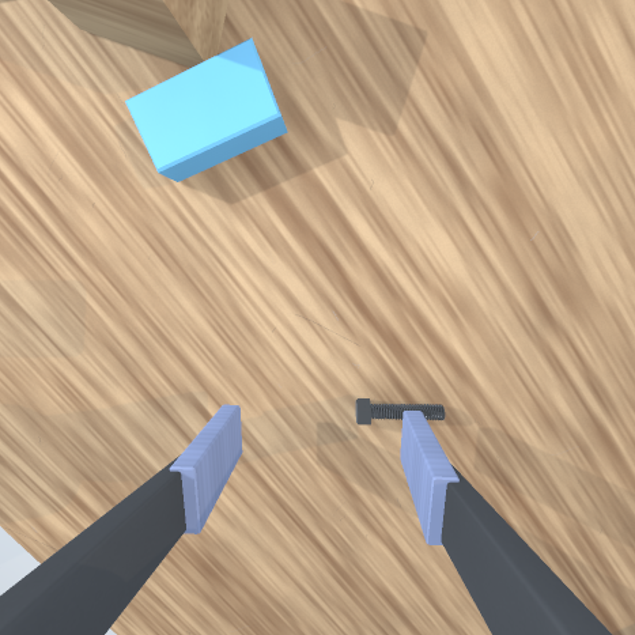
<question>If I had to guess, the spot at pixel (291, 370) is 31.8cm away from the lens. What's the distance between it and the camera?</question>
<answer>14.9cm</answer>
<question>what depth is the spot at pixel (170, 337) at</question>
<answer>15.1cm</answer>
